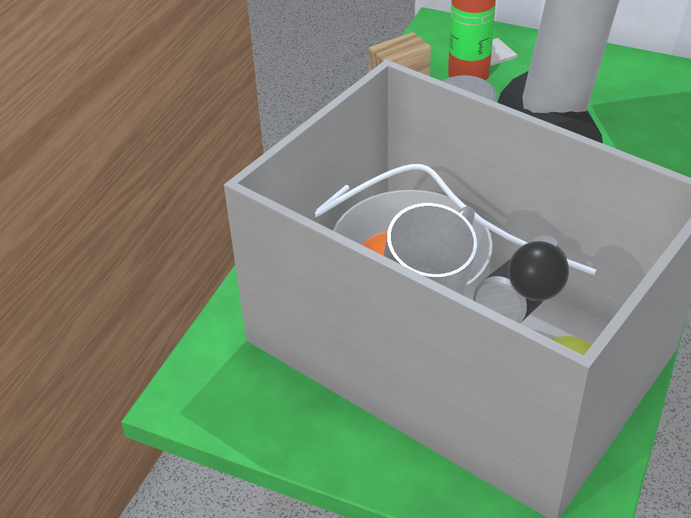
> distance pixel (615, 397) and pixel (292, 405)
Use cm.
They're about 32.4cm apart.
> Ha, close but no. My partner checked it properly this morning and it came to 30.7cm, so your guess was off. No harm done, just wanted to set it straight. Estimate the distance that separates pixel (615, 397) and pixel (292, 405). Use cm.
I get 30.7cm.
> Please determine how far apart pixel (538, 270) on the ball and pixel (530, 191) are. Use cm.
I get 18.4cm.
